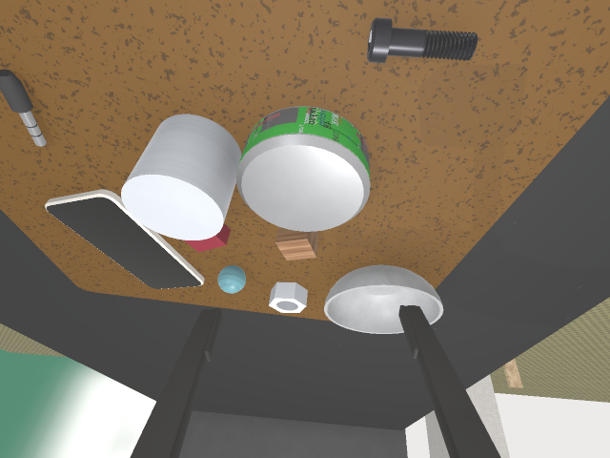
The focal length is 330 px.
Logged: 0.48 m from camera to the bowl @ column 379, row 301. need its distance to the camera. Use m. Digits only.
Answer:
0.48
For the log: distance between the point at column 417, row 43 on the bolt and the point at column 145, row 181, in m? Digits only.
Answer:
0.199
